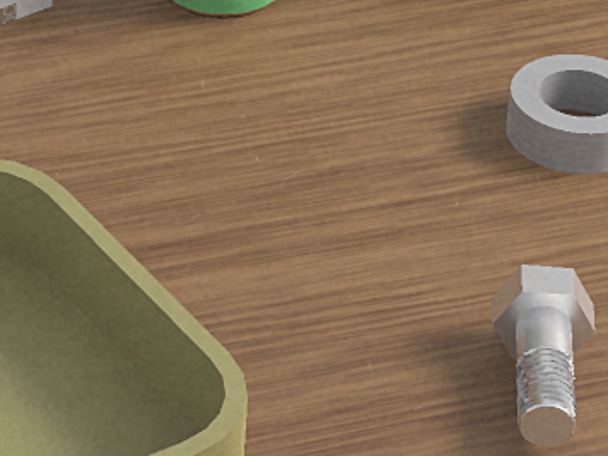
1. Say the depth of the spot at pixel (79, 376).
~111.5 centimeters
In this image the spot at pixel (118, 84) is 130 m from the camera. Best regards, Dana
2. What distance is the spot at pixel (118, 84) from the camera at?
Roughly 126.3 centimeters. The 130 m figure must have the wrong number or unit.
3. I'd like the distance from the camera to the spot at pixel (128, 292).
~110.6 centimeters
